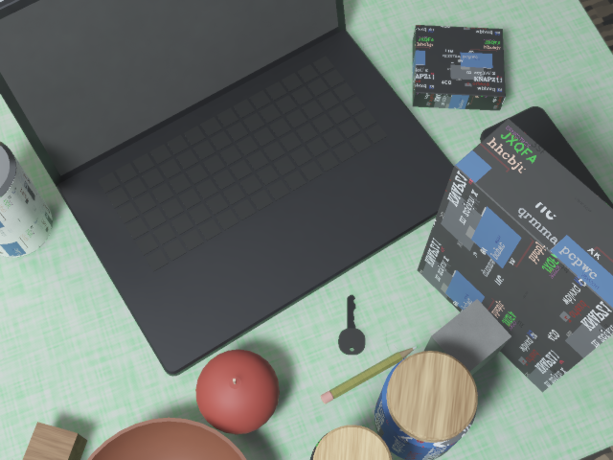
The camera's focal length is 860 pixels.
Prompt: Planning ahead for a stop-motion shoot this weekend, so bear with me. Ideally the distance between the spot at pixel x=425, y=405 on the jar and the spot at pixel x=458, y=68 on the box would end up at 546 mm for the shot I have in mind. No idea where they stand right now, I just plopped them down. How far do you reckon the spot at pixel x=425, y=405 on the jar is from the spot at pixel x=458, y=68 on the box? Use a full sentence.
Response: The spot at pixel x=425, y=405 on the jar and the spot at pixel x=458, y=68 on the box are 366 mm apart.

